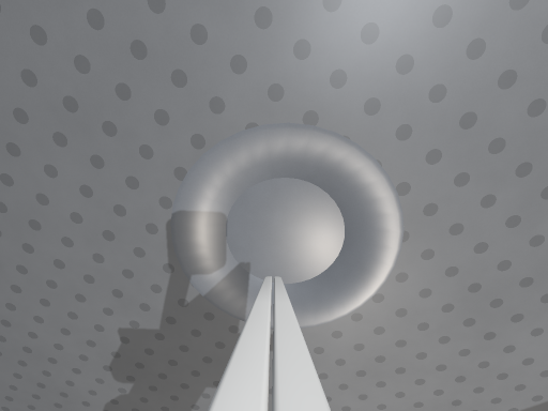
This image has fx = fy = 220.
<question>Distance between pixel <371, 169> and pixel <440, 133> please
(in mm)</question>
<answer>50</answer>
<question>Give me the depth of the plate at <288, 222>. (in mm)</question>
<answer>154</answer>
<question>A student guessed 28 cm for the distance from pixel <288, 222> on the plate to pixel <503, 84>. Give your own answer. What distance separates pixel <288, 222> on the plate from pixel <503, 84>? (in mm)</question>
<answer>145</answer>
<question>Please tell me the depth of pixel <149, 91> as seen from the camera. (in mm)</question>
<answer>132</answer>
